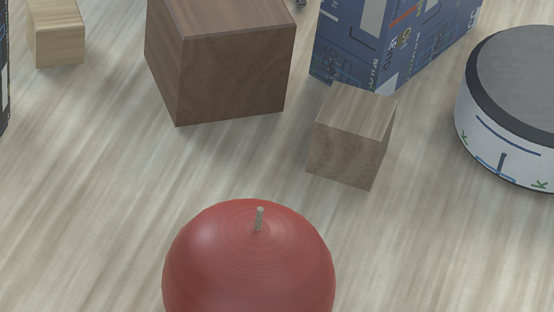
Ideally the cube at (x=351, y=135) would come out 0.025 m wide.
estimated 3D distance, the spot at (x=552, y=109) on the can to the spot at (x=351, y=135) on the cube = 0.091 m.
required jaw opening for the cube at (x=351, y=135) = 0.032 m.
